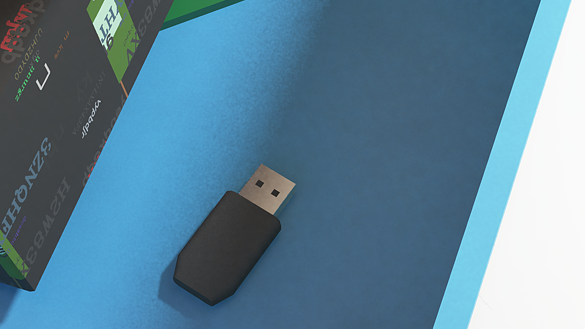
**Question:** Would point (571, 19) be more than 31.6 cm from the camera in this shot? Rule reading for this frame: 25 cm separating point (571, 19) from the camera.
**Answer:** no

